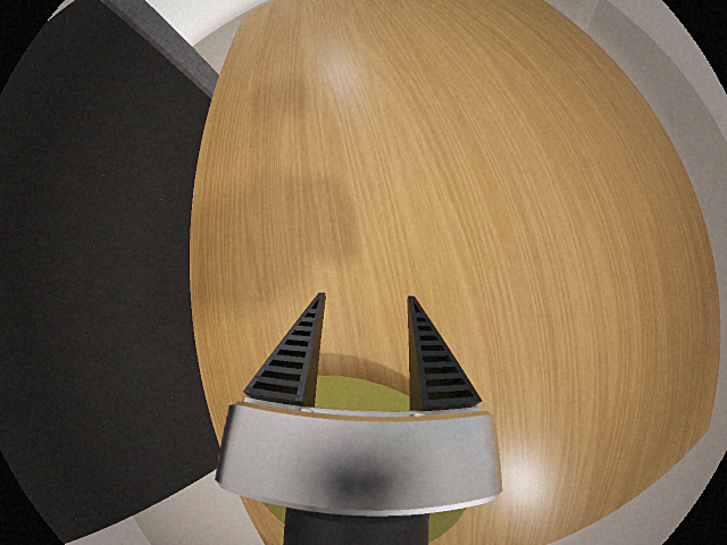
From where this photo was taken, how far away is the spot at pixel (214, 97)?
Somewhere near 34.4 centimeters.
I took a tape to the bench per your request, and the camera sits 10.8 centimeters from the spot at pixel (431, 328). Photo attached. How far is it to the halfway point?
Going by the figure you gave, it's 5.4 centimeters.
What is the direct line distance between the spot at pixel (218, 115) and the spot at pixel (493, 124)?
42.8 centimeters
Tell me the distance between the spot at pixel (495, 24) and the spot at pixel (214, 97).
54.2 centimeters
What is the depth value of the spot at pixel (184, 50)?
63.5 centimeters.
